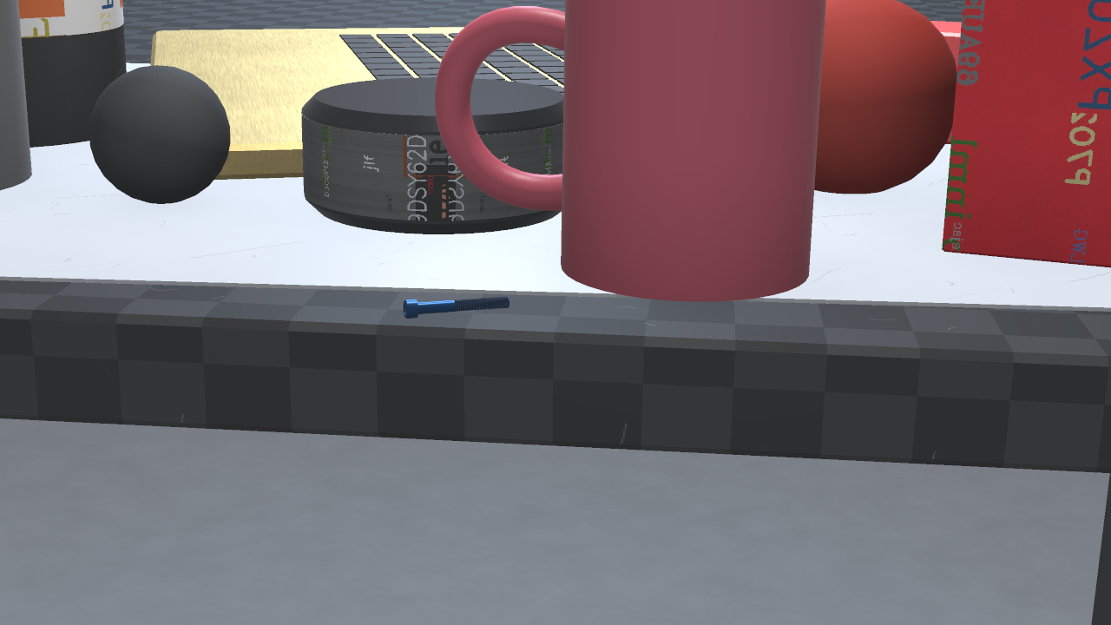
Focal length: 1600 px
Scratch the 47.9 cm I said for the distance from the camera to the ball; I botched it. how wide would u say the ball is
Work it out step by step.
Distance ≈ 48.8 cm
Edge pixels: (89, 134), (229, 134)
Size in the image = 229 - 89 = 140 px
Real size = distance × size in the image / focal length = 48.8 × 140 / 1600 = 4.3 cm
